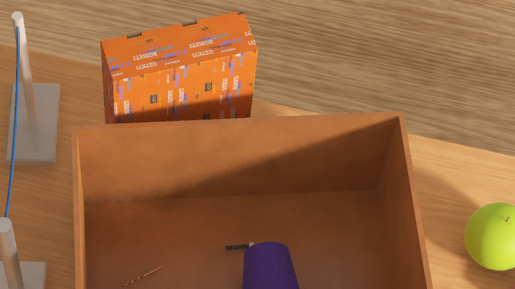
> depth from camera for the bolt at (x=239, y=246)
1.61m
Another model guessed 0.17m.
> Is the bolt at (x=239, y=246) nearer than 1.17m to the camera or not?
no
